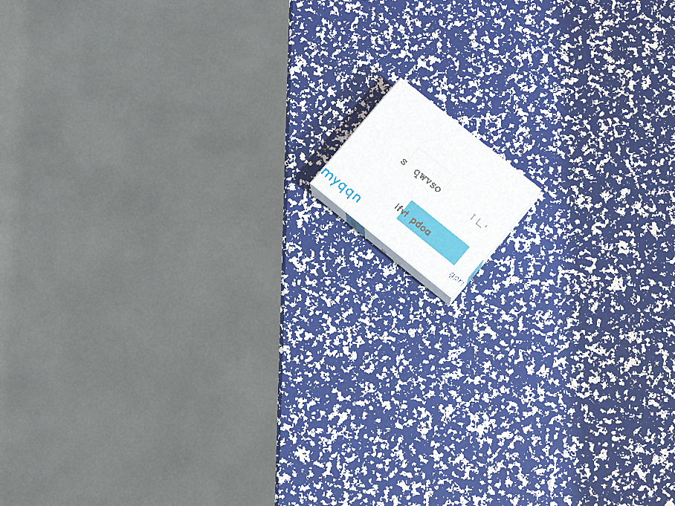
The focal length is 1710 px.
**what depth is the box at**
It's 825 millimeters away.

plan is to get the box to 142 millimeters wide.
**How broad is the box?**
Around 89 millimeters across.

